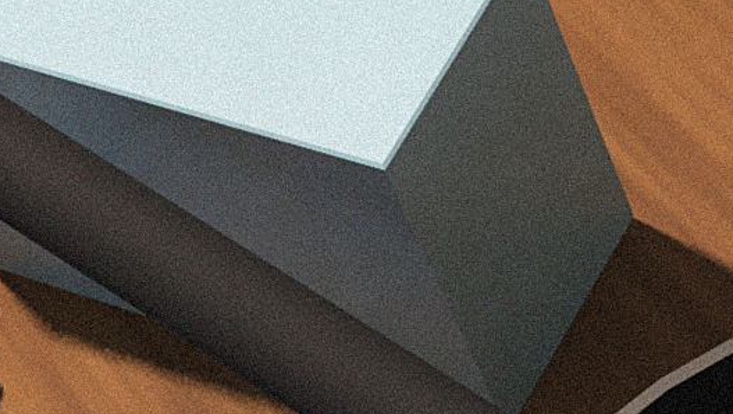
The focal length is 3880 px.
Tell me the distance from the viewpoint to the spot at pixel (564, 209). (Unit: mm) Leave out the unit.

846

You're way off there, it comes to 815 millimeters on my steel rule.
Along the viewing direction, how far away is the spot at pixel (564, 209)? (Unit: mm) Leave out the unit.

815

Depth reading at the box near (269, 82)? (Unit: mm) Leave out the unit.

770

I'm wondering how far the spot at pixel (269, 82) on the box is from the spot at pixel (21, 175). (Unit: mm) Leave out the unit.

56

